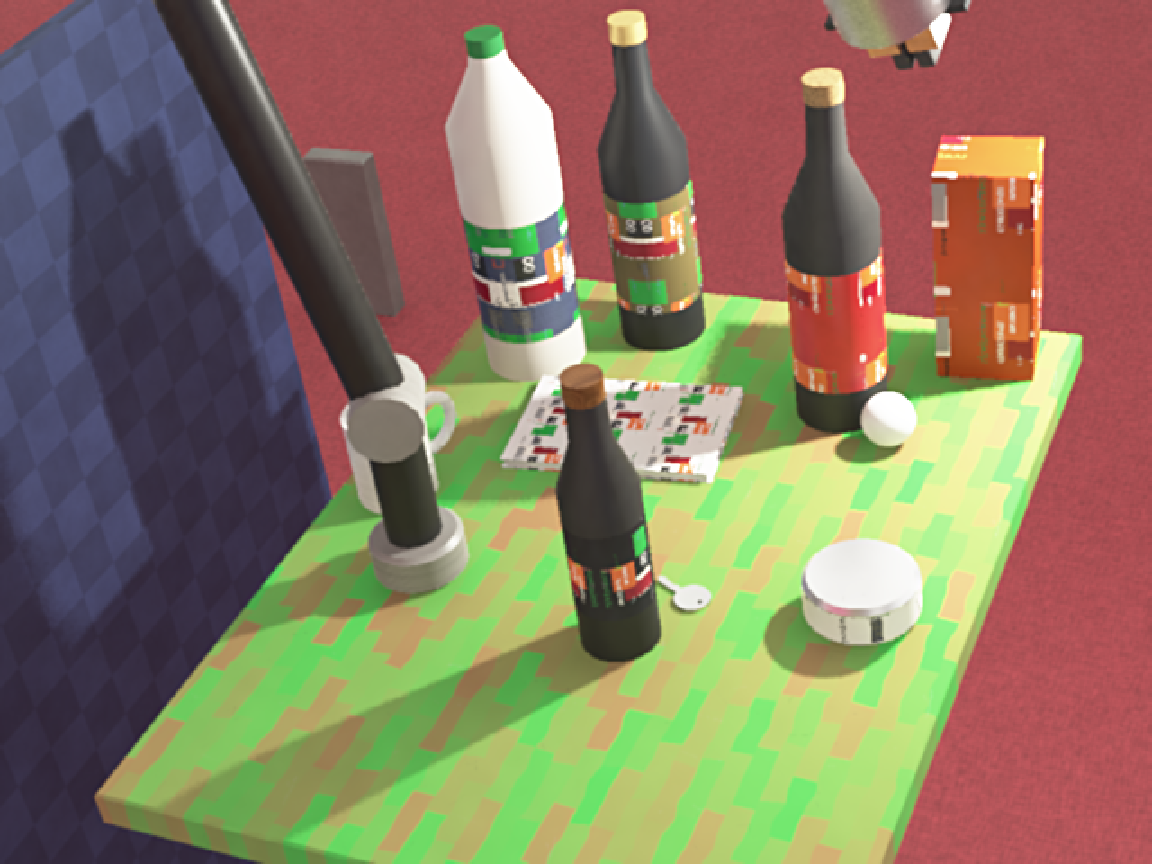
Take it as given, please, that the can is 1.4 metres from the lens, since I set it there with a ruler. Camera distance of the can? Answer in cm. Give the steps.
Depth = 140.0 cm (as stated)
There's nothing to calculate: the depth is 140.0 cm.
